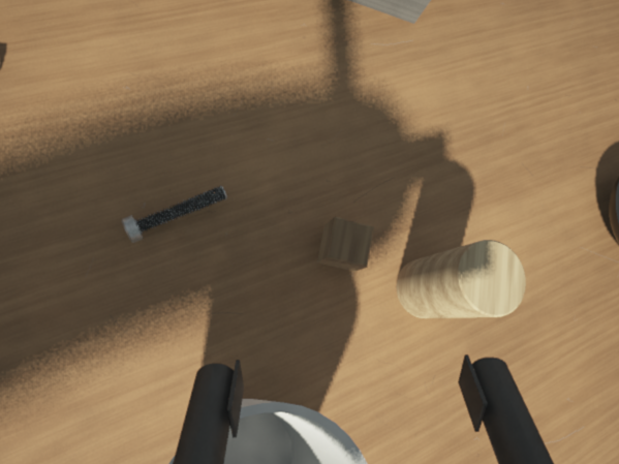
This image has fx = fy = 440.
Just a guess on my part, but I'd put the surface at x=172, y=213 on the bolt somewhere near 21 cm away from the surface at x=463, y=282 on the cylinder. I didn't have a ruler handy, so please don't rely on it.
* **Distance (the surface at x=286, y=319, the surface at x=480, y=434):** 12.2 cm
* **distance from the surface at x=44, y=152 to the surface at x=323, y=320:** 15.9 cm
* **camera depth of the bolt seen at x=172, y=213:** 21.3 cm
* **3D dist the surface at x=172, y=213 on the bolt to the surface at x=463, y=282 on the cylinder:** 13.7 cm
